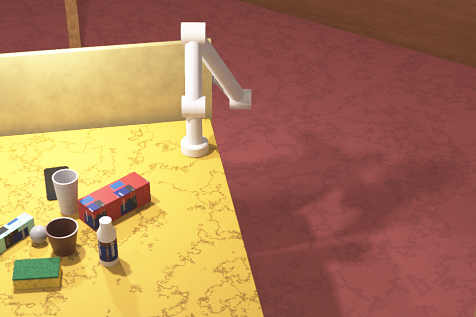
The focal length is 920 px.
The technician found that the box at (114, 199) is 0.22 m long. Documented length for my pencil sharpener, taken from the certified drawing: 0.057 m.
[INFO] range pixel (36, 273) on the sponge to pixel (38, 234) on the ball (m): 0.15
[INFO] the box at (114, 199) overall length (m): 0.22
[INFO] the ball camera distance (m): 2.49
